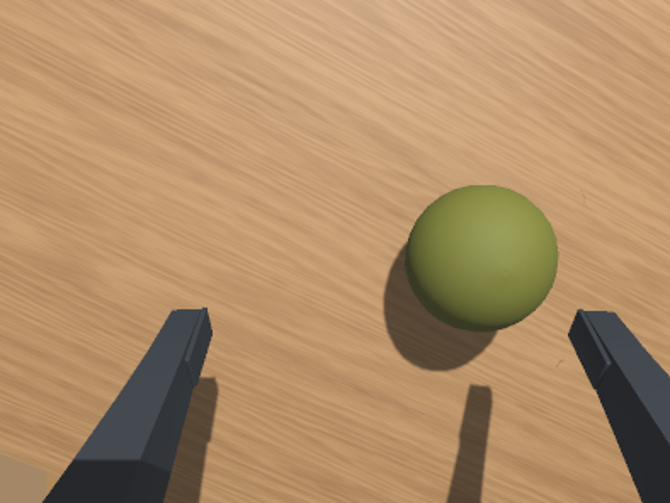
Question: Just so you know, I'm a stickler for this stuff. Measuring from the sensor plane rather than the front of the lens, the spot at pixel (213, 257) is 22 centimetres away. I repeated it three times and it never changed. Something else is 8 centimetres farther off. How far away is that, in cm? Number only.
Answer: 30

